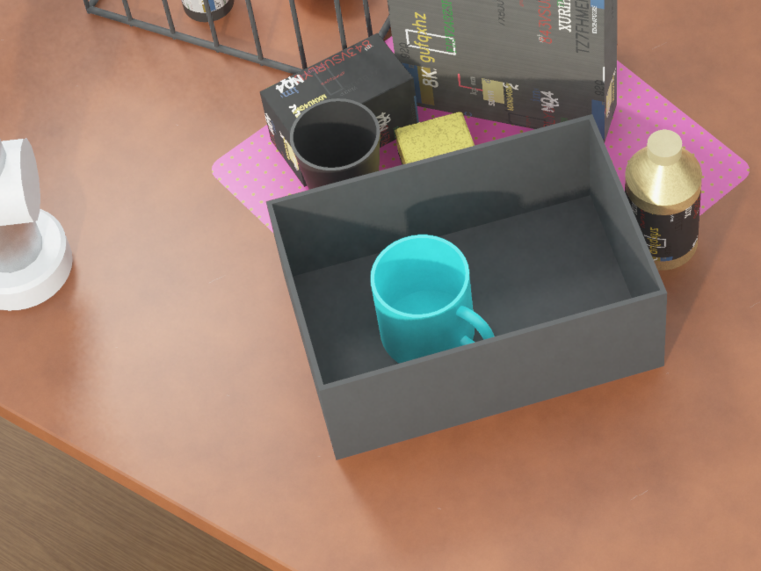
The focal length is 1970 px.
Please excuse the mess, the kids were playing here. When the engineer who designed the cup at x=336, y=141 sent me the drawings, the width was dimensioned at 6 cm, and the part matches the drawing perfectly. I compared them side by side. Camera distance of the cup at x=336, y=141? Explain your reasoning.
Real size = 6.0 cm (given)
Edges: (293, 151), (379, 128)
Size in the image = sqrt((379 - 293)**2 + (151 - 128)**2) = 89 px
Depth = focal length * real size / size in the image = 1970 * 6.0 / 89 = 132.8 cm
